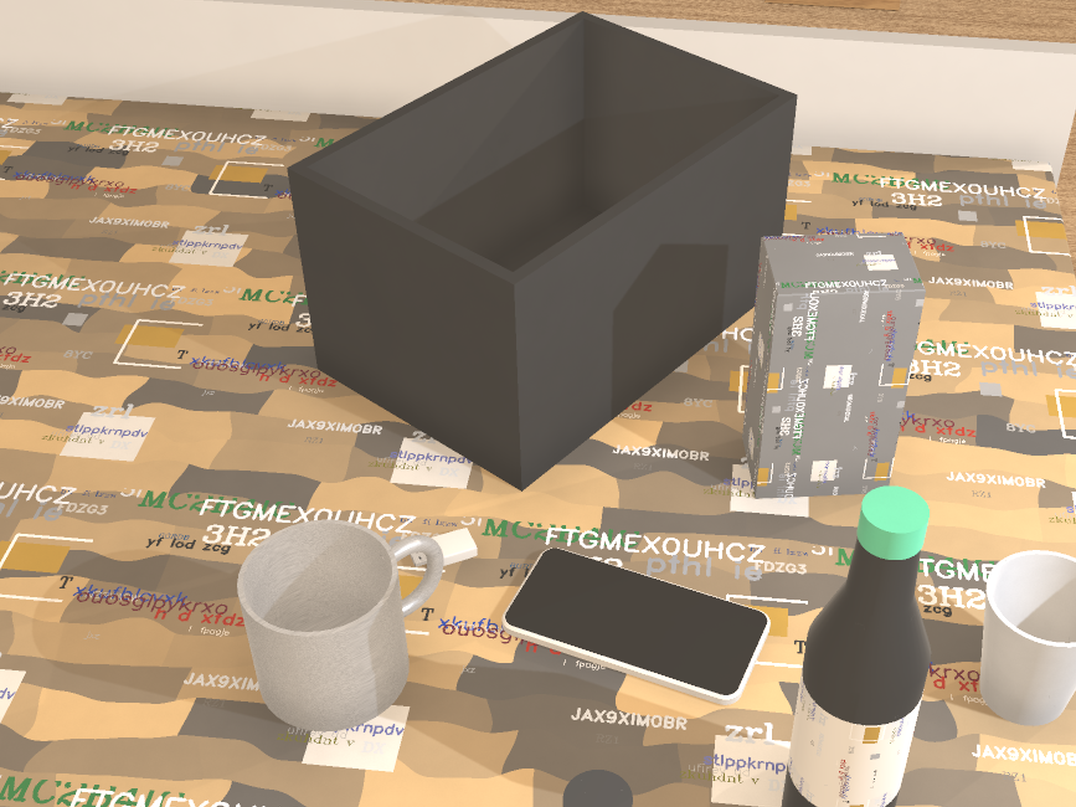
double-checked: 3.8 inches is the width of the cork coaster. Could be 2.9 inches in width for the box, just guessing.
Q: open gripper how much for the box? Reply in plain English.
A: 4.1 inches
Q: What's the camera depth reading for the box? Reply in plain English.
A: Somewhere near 36.2 inches.
